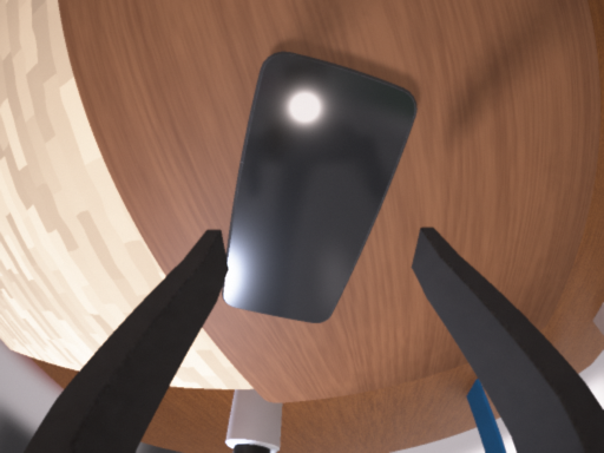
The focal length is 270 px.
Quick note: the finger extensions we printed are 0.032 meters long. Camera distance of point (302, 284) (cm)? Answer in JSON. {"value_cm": 16.1}
